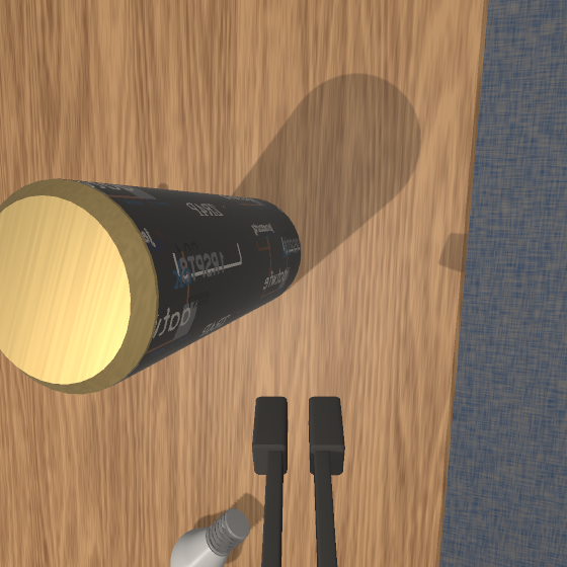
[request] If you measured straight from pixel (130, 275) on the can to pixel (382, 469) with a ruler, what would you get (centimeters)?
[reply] 18 centimeters
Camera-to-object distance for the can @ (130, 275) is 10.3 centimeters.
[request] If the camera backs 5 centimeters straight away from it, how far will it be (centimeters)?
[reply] 15.3 centimeters
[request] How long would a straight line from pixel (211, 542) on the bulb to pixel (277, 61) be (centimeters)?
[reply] 24.3 centimeters
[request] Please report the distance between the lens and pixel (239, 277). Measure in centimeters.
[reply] 15.3 centimeters
